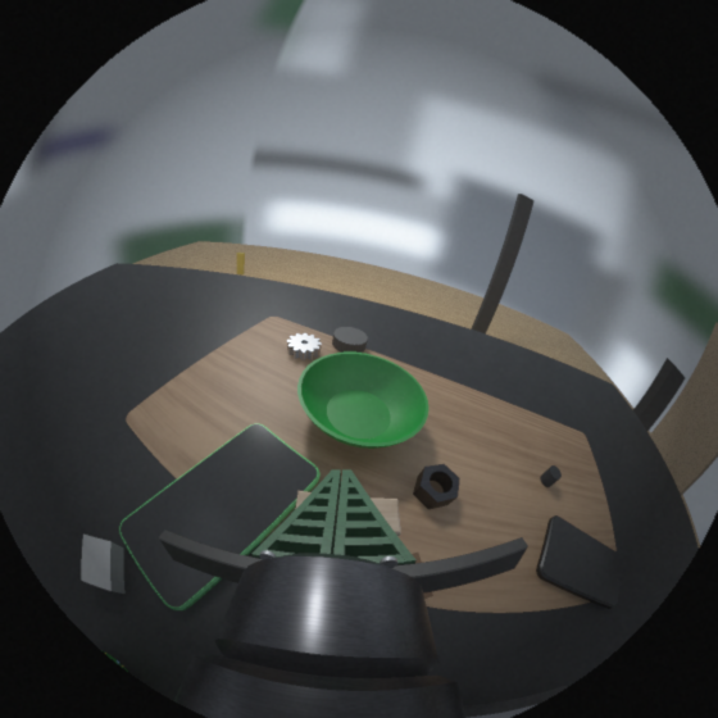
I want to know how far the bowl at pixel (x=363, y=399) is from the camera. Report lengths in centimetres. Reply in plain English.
Its depth is about 24.4 cm.
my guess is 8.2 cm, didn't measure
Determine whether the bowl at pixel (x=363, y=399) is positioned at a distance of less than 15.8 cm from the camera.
No
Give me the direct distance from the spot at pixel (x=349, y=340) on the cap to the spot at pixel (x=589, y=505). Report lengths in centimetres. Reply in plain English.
~37.8 cm
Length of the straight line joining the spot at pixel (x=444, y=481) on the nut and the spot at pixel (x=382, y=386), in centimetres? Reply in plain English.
Just about 11.7 cm.
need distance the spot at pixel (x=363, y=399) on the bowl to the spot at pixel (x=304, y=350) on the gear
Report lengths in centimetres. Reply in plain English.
Around 9.2 cm, point to point.
